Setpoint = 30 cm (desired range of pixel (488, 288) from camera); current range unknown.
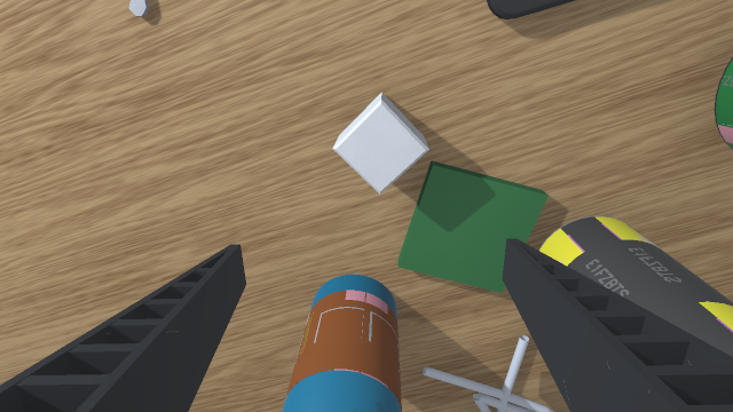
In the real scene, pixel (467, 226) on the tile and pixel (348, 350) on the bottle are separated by 8 cm, point to point.
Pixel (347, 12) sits 17 cm from the camera.
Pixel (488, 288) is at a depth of 20 cm.
